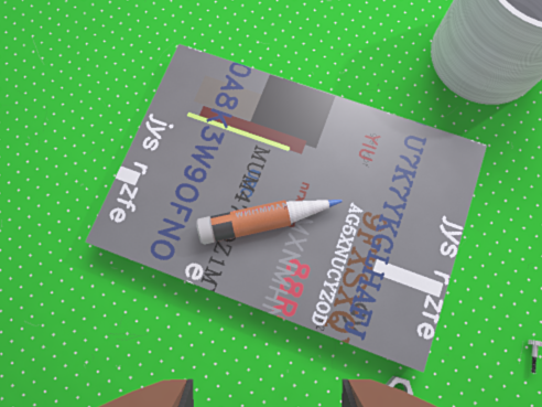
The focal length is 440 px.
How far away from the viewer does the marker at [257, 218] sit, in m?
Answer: 0.249
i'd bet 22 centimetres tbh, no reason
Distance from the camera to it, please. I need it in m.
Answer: 0.249
